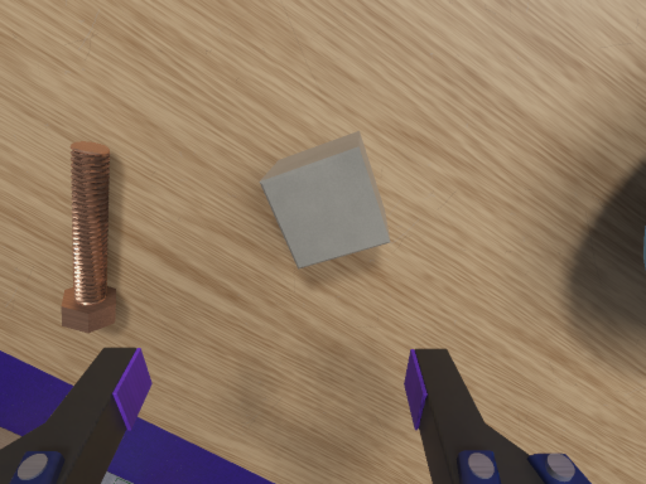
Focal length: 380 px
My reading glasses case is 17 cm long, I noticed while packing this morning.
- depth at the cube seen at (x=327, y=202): 18 cm
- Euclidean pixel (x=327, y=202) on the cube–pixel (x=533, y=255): 14 cm
